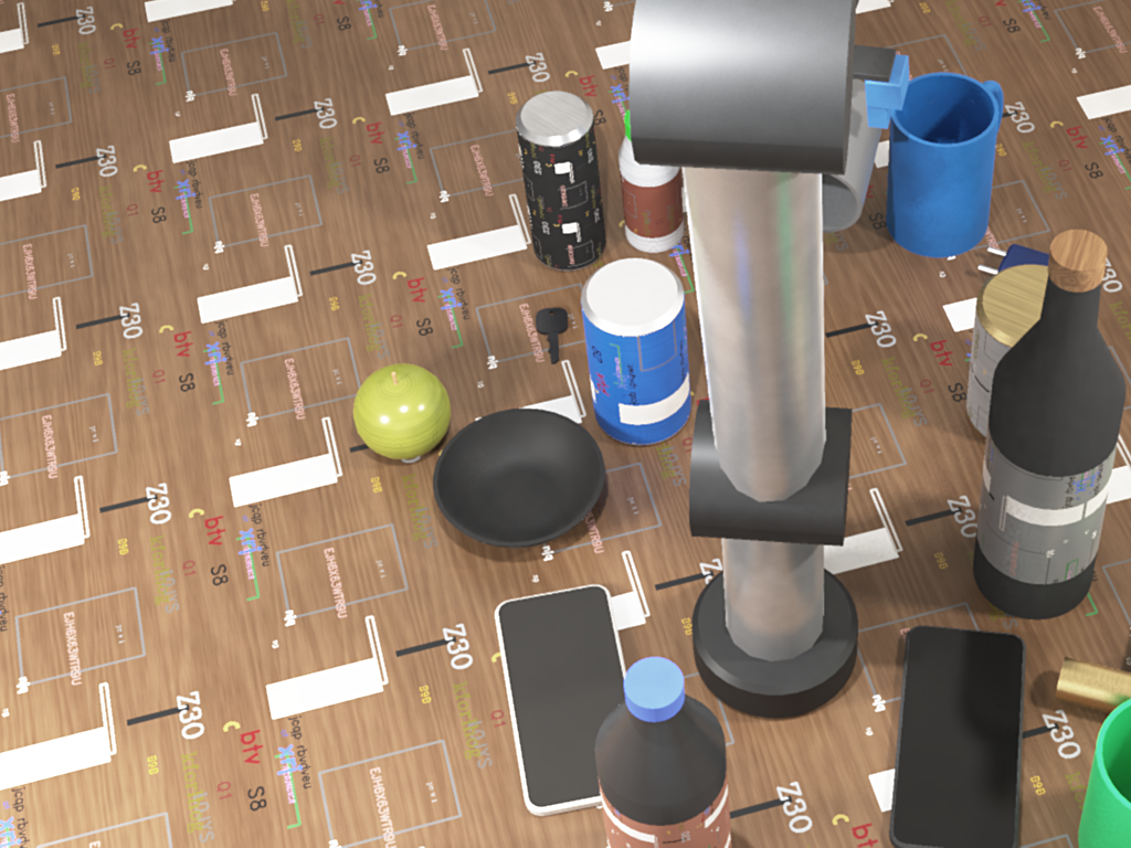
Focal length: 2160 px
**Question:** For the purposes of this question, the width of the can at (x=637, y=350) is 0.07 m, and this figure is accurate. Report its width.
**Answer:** 0.07 m

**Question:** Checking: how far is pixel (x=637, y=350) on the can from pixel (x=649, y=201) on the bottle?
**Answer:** 0.21 m

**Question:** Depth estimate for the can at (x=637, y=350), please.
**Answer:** 1.52 m

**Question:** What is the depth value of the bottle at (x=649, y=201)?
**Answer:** 1.68 m

